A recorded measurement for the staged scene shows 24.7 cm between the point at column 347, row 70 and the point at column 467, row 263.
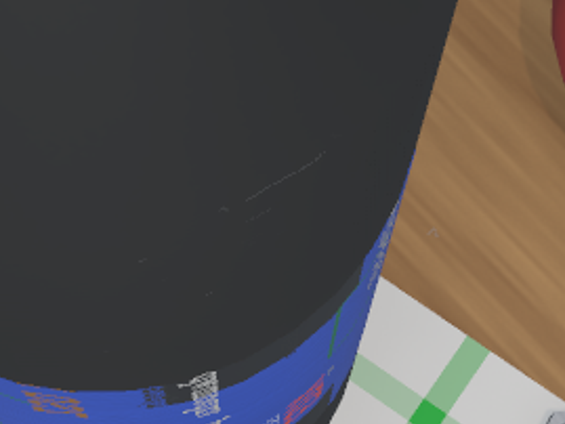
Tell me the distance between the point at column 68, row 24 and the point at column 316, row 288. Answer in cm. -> 8.9
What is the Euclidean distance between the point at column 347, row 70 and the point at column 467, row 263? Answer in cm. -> 24.7
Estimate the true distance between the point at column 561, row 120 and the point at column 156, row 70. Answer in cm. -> 27.5
